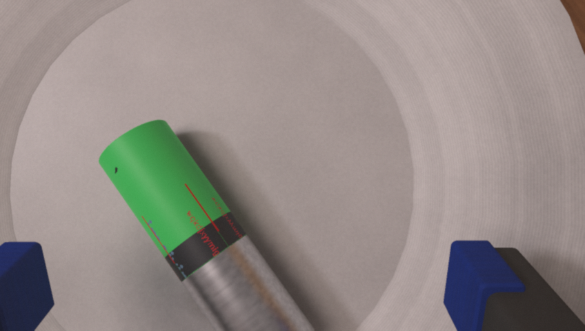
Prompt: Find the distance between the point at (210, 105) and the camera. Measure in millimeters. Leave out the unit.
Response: 135

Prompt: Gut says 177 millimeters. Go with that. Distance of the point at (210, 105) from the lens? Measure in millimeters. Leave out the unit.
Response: 135

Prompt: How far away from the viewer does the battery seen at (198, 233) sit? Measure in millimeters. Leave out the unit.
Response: 112

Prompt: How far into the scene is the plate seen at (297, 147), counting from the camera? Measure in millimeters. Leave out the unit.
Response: 132

